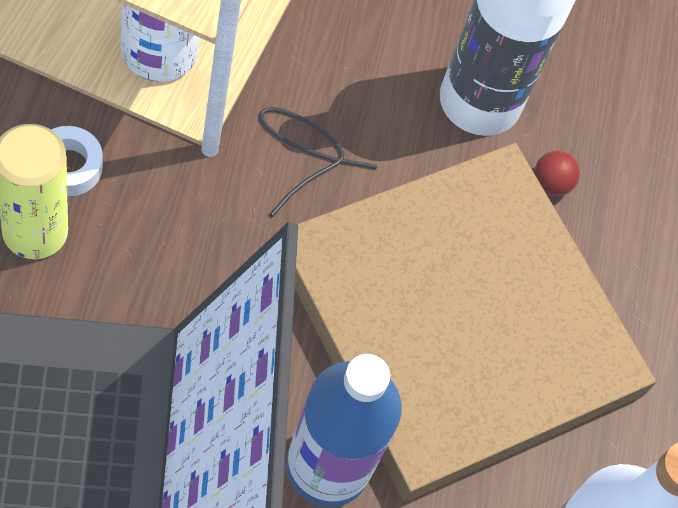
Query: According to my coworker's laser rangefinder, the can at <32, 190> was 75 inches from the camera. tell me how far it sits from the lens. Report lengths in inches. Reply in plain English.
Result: 75 inches.
